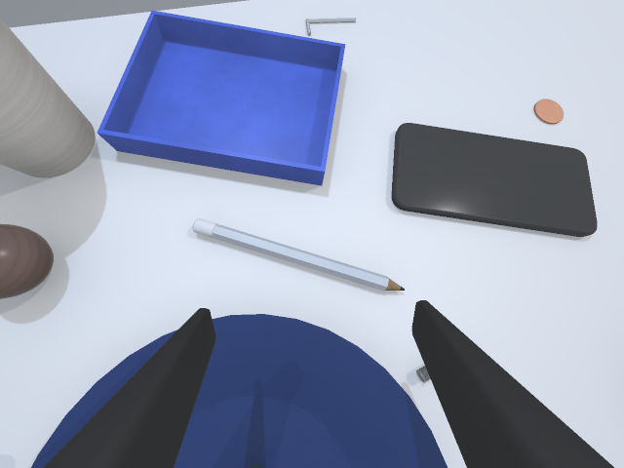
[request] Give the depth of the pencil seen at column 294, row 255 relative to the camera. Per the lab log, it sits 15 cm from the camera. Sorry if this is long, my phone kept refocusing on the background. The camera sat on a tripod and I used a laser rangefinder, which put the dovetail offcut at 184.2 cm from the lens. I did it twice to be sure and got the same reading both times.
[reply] 15 cm.
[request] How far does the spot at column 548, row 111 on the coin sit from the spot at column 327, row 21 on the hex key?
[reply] 17.5 cm.
